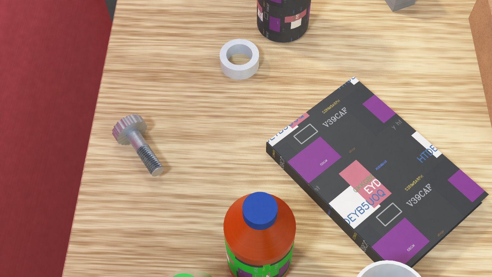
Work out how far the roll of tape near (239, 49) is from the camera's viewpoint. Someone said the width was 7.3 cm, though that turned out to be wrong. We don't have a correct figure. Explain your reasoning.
Actual span ≈ 4.7 cm
Endpoints: (220, 59), (258, 59)
Span in the image = 258 - 220 = 38 px
Focal length ≈ 610 px
Depth = focal length × actual span / span in the image = 610 × 4.7 / 38 = 75.4 cm
